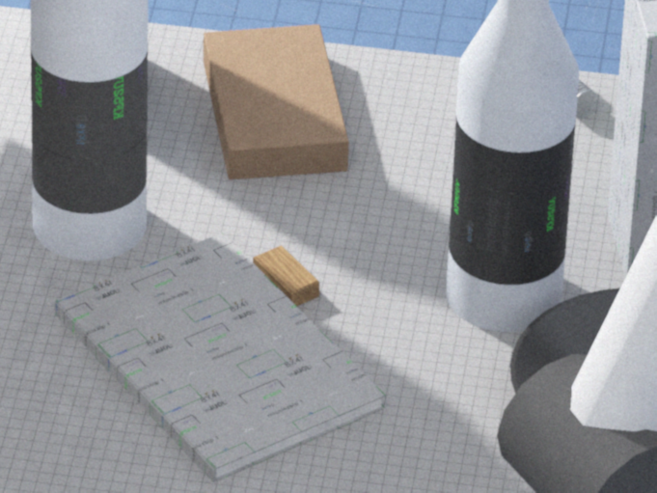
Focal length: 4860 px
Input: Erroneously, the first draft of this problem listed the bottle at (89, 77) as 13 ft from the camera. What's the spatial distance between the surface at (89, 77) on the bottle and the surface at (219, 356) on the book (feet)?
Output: 0.6
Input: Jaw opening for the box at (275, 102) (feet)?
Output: 0.3
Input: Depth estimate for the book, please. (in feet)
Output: 10.2
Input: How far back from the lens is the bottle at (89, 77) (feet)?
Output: 10.2
